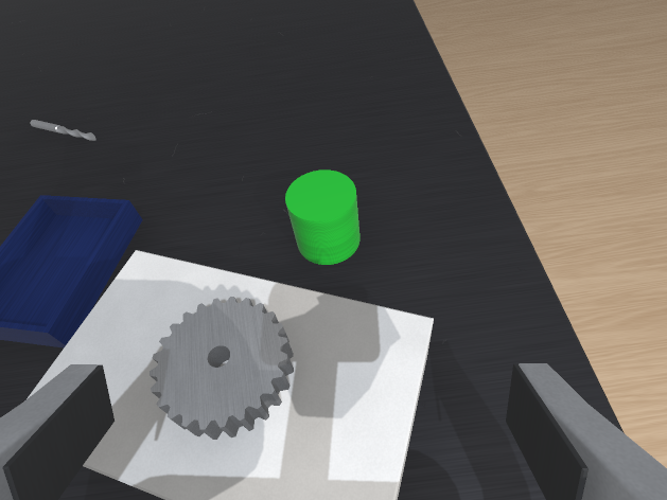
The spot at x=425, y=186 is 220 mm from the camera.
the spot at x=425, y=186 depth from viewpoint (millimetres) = 220
